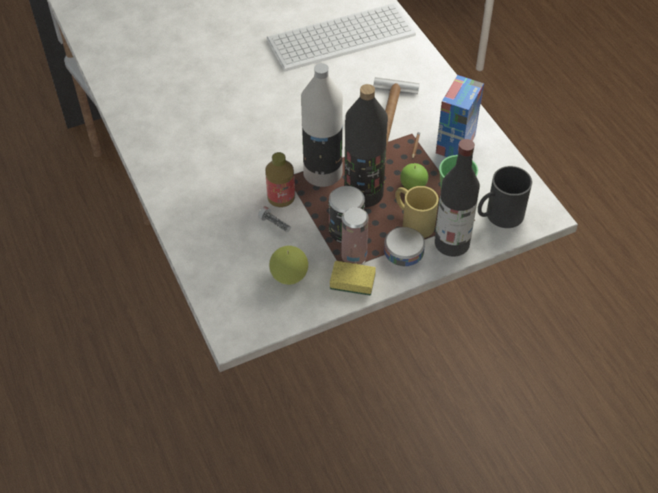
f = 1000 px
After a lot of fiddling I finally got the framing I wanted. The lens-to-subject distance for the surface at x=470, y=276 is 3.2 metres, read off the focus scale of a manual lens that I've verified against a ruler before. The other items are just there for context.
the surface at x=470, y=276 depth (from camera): 3.2 metres
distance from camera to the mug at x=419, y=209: 2.16 metres
